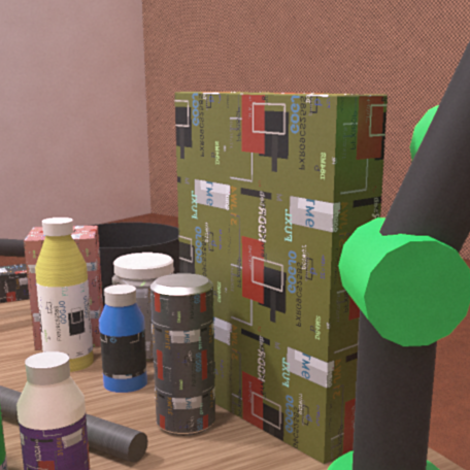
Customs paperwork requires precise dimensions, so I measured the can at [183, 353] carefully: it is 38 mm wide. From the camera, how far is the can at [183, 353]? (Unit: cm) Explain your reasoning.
Actual size = 3.8 cm (as stated)
Edges: (153, 355), (213, 353)
Size in pixels = √((213 - 153)² + (355 - 353)²) = 60 px
Focal length ≈ 680 px
Depth = focal length × actual size / size in pixels = 680 × 3.8 / 60 = 43.1 cm
